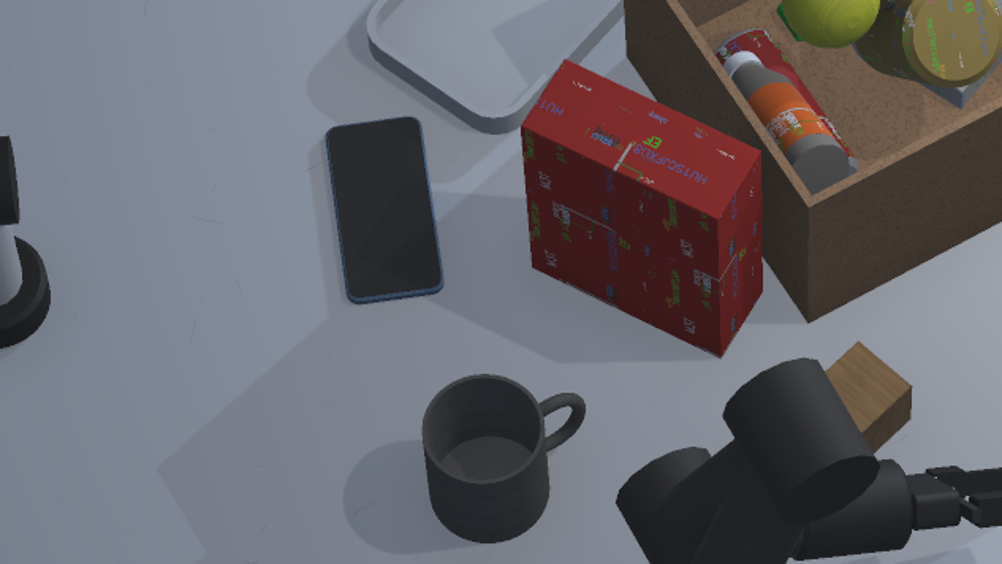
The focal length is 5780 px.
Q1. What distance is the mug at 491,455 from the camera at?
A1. 4.09 metres.

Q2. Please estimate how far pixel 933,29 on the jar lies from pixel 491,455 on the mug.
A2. 0.43 metres.

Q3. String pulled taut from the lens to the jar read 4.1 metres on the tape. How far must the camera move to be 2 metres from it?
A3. 2.1 metres.

